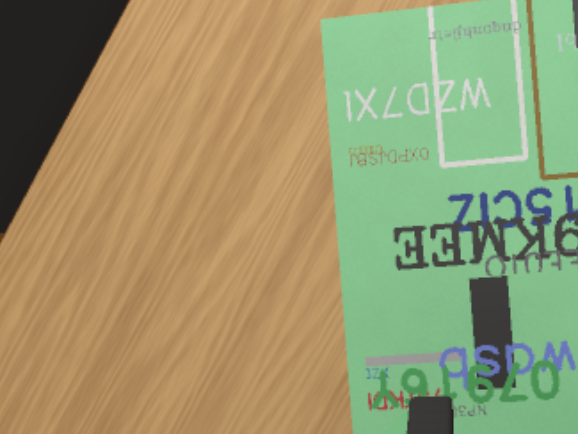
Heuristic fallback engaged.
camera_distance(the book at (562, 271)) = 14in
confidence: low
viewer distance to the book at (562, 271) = 10in
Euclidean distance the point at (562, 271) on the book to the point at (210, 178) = 4in
